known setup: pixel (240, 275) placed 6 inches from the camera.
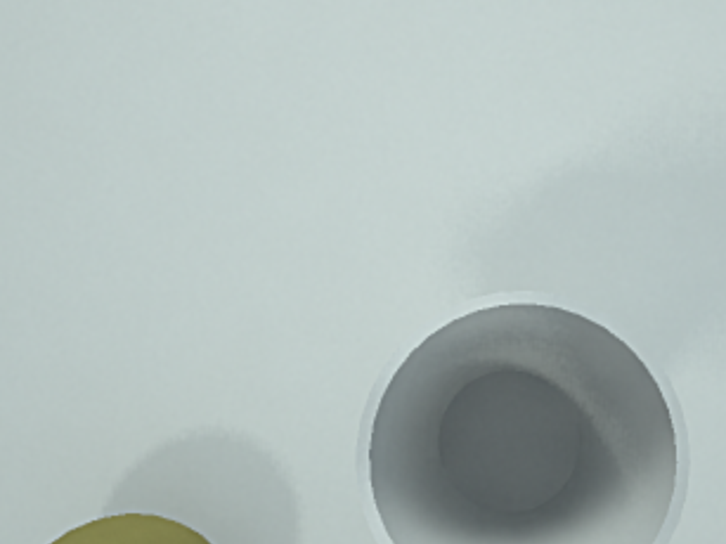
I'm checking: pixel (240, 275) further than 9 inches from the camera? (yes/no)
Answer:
No.
